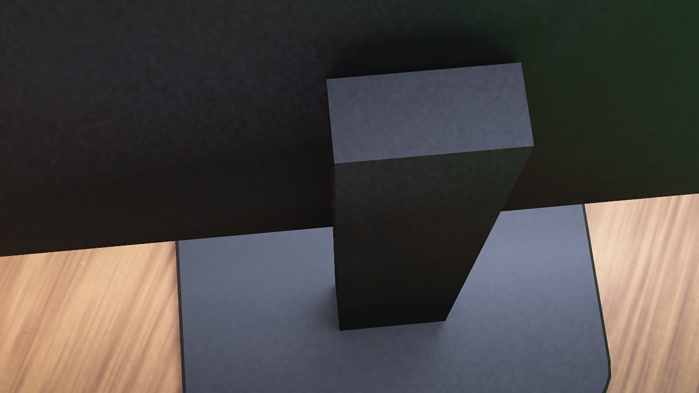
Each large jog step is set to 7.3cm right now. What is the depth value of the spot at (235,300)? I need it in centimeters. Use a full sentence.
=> The distance between the lens and the spot at (235,300) is 55cm.
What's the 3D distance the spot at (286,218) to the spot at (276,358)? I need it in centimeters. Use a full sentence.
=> The direct distance between the spot at (286,218) and the spot at (276,358) works out to 13cm.
